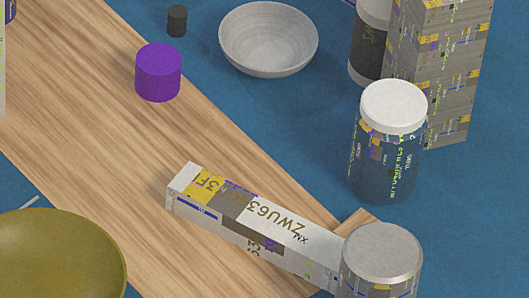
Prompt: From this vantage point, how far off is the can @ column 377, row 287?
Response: About 2.12 metres.

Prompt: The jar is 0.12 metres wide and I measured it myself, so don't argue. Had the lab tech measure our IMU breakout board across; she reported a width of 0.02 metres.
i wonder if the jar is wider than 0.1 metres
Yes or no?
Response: Yes.

